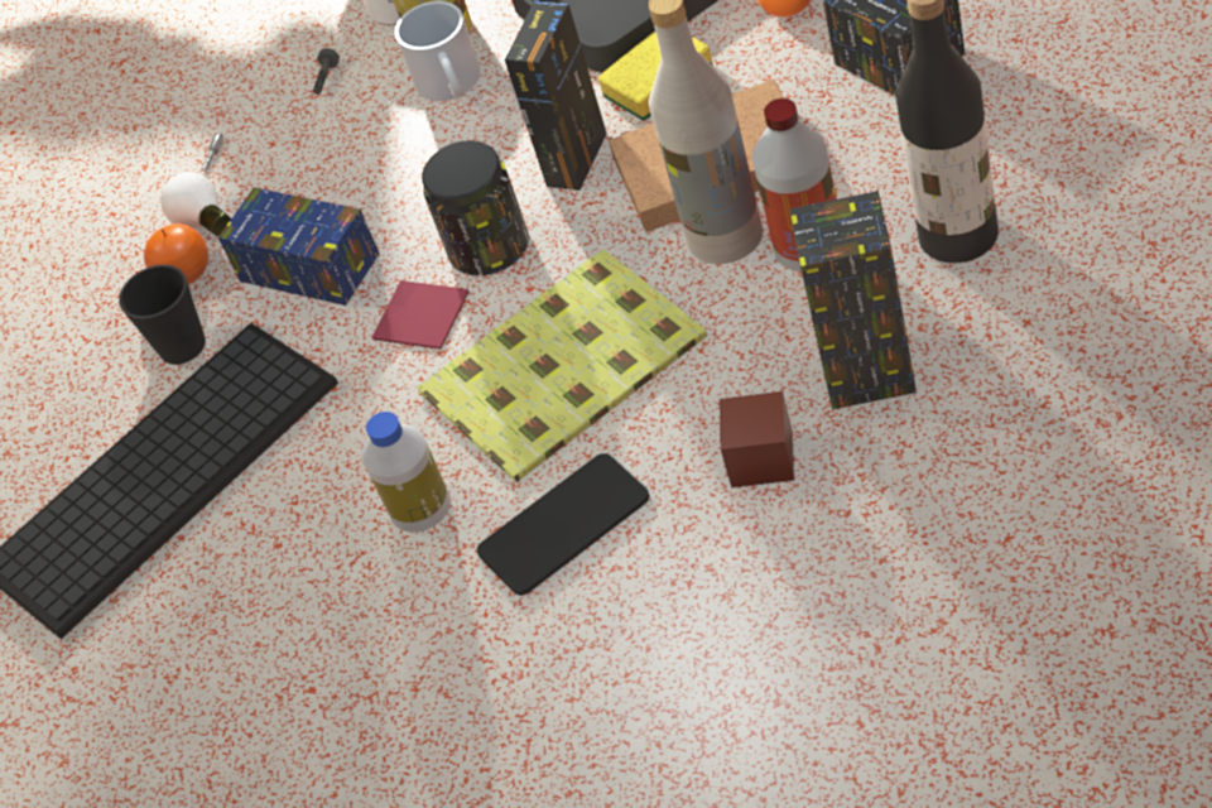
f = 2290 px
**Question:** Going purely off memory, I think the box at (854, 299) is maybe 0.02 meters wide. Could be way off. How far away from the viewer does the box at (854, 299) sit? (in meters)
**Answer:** Along the camera's viewing axis, the box at (854, 299) is 1.96 meters out.

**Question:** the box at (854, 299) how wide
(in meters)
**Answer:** The box at (854, 299) measures 0.08 meters across.

